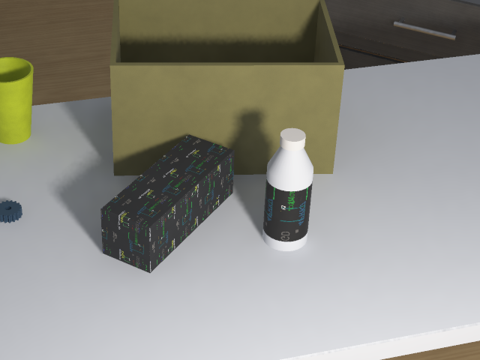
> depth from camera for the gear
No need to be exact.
The scene depth at the gear is 1.3 m.
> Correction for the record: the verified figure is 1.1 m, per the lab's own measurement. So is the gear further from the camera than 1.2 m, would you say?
Nope.
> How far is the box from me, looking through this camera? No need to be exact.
The camera is separated from the box by 1 m.
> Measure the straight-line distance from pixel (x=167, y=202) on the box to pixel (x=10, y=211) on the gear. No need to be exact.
Measured in 3D, the distance from pixel (x=167, y=202) on the box to pixel (x=10, y=211) on the gear is 0.2 m.
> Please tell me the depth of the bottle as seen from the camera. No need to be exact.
Measured from the camera, the bottle is 1 m away.
